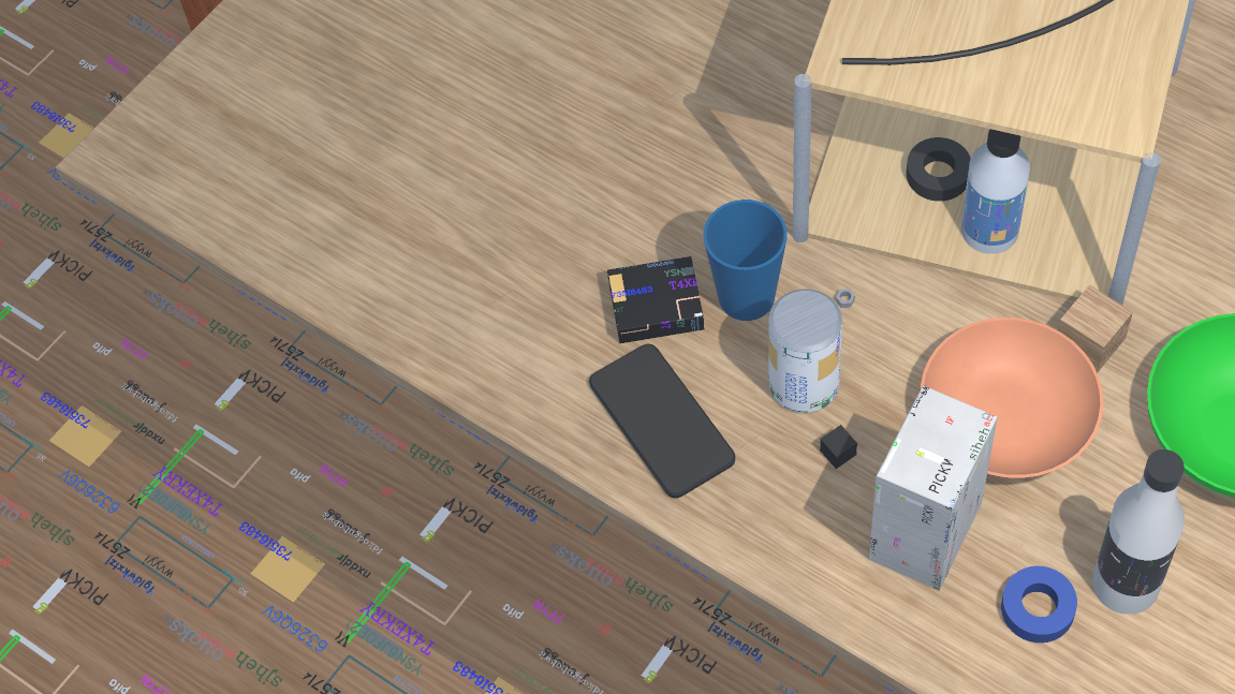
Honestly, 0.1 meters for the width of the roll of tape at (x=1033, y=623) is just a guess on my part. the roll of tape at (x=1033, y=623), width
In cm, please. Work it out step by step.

Depth ≈ 190.4 cm
Edge pixels: (1003, 595), (1074, 613)
Size in pixels = √((1074 - 1003)² + (613 - 595)²) = 73 px
Focal length ≈ 2170 px
True size = depth × size in pixels / focal length = 190.4 × 73 / 2170 = 6.4 cm
